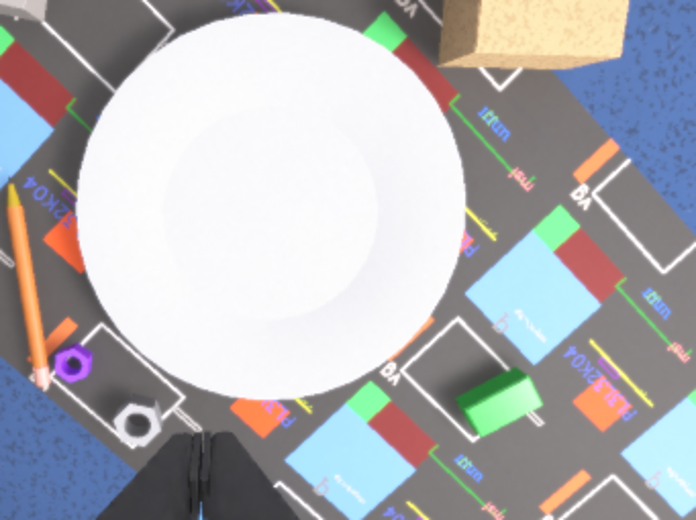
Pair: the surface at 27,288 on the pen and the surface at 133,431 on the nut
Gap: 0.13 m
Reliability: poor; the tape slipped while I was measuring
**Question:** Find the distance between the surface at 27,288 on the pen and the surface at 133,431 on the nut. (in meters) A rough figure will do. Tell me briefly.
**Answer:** ~0.11 m

